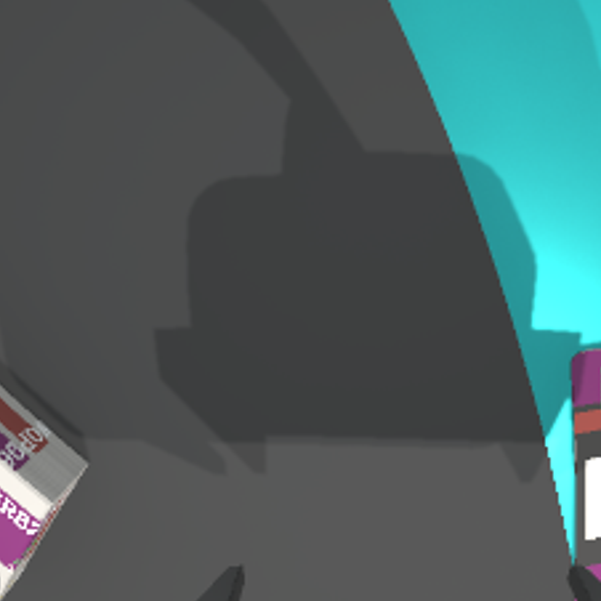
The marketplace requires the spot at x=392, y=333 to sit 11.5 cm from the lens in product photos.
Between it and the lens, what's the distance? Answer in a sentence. That's 11.9 cm.
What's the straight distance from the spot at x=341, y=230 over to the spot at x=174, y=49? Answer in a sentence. I get 5.7 cm.
